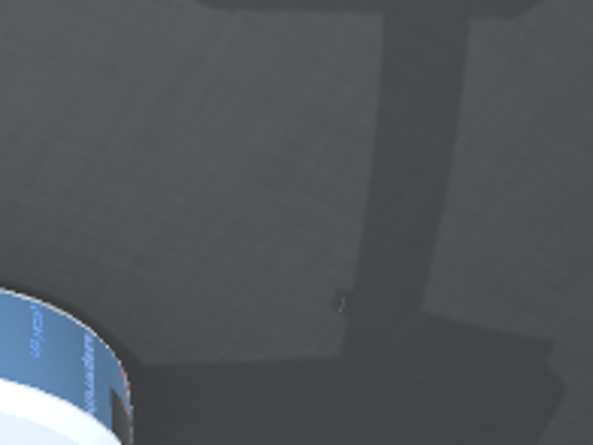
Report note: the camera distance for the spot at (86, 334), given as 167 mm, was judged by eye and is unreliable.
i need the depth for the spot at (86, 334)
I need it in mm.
Approx. 179 mm
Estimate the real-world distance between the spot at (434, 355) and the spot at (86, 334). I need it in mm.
Approx. 98 mm
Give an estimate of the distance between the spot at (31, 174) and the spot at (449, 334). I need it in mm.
Approx. 121 mm
